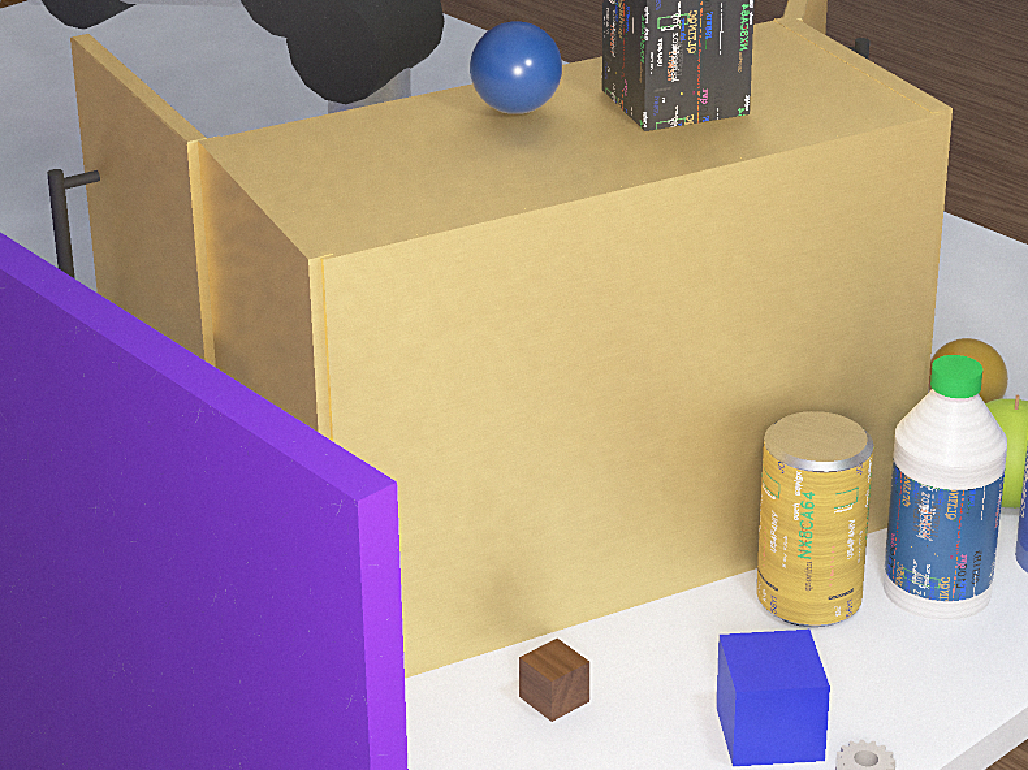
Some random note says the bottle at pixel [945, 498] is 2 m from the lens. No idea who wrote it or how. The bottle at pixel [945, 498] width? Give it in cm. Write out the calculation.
Distance from the camera ≈ 137.1 cm
Opposite edges: (892, 482), (1000, 492)
Span in the image = √((1000 − 892)² + (492 − 482)²) = 108 px
Focal length ≈ 2240 px
Physical span = distance from the camera × span in the image ÷ focal length = 137.1 × 108 ÷ 2240 = 6.6 cm
